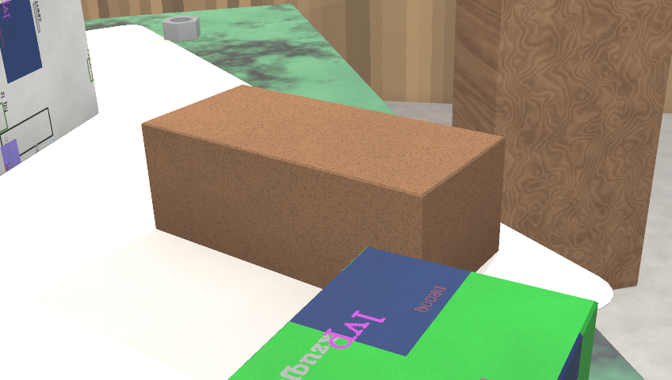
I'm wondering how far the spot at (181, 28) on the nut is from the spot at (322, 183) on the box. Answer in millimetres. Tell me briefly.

Estimated: 478 millimetres.

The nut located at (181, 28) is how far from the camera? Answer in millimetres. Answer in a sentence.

Its depth is about 750 millimetres.

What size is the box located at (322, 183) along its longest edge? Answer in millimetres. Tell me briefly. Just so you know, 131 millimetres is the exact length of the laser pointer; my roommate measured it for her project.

around 170 millimetres

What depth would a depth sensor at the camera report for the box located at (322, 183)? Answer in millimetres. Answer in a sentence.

The camera is 319 millimetres from the box located at (322, 183).

